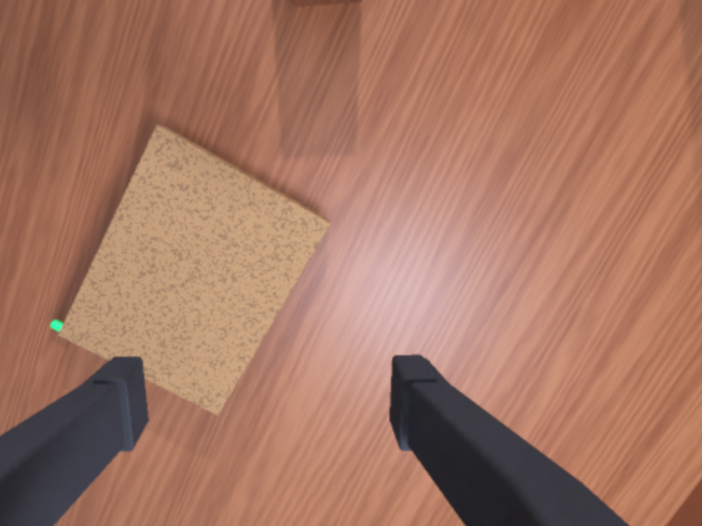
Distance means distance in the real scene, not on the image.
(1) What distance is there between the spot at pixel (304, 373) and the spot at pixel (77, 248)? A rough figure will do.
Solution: 20 centimeters
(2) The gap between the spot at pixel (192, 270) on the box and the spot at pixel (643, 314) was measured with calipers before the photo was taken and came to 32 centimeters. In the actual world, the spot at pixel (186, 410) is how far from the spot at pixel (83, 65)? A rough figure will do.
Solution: 25 centimeters
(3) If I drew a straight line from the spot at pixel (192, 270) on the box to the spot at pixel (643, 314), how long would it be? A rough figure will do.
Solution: 32 centimeters
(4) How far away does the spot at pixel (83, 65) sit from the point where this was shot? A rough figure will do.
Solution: 28 centimeters
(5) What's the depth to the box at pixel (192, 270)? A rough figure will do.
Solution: 29 centimeters
